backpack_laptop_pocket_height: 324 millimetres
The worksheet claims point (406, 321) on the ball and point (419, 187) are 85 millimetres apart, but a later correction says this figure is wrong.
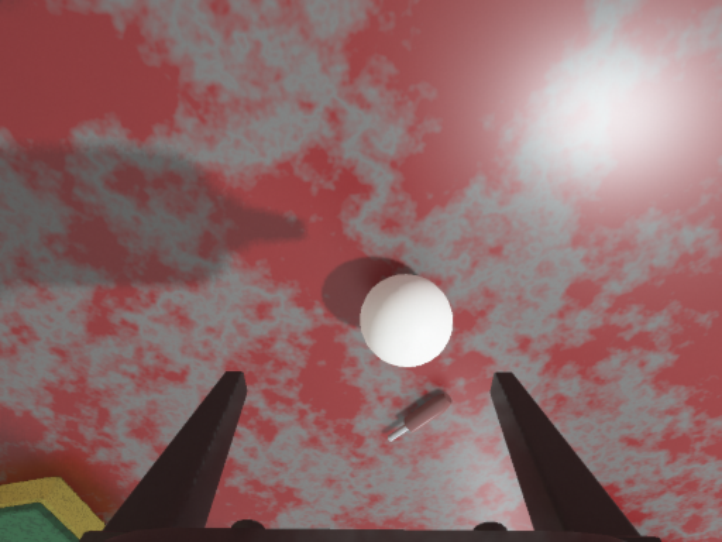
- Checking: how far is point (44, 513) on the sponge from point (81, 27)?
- 295 millimetres
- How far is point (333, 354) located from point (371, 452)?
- 87 millimetres
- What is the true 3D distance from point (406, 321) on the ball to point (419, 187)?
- 61 millimetres
